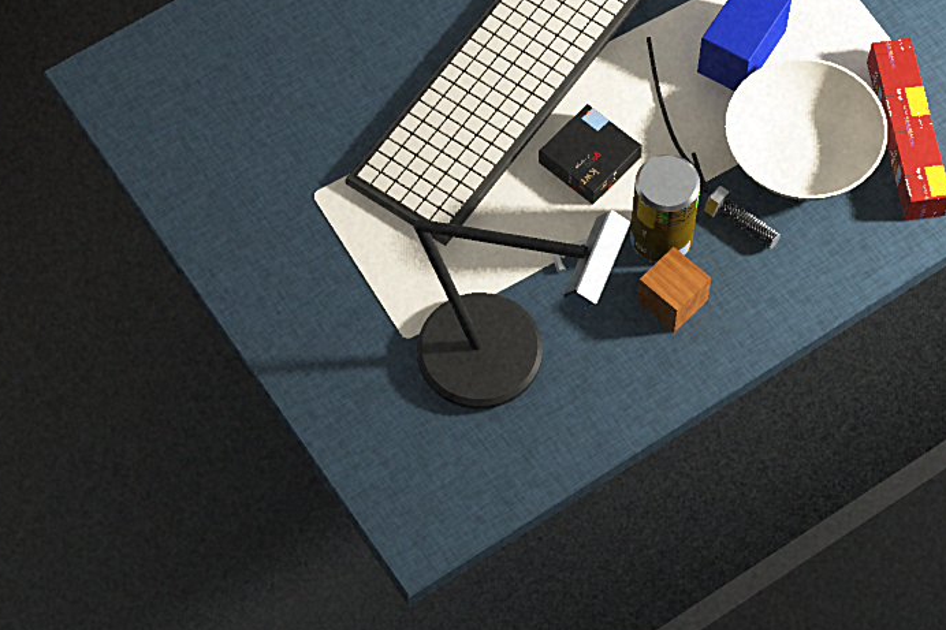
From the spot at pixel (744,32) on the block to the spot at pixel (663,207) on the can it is 0.9 ft.
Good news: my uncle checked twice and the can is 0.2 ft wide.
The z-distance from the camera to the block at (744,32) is 8.8 ft.
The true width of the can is 0.2 ft.
